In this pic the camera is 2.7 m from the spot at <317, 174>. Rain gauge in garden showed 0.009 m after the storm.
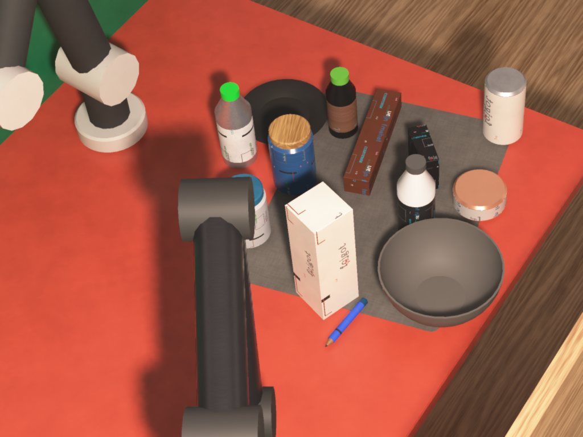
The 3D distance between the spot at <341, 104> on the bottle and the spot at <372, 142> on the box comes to 0.1 m.
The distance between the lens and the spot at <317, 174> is 2.7 m.
